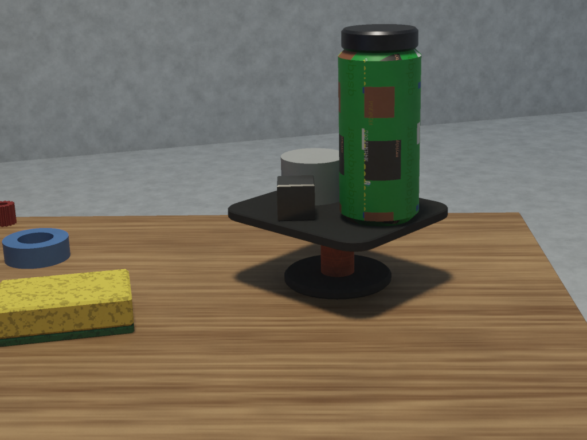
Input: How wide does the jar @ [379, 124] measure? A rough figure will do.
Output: Approximately 0.06 meters
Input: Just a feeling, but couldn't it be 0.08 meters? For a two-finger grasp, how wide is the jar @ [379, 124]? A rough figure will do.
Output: Approximately 0.06 meters
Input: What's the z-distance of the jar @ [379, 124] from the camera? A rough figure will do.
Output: Approximately 0.68 meters
